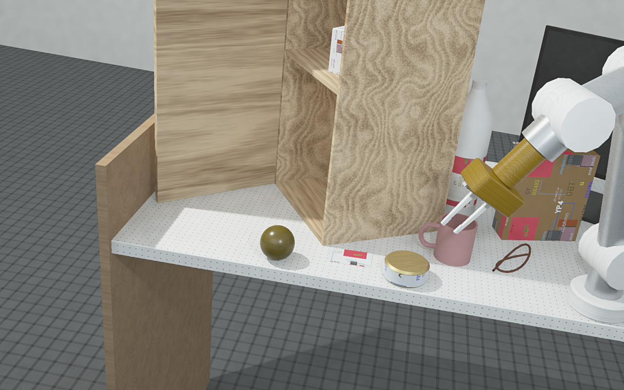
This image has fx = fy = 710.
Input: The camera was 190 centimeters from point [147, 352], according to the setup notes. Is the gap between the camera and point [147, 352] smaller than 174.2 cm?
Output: Nope
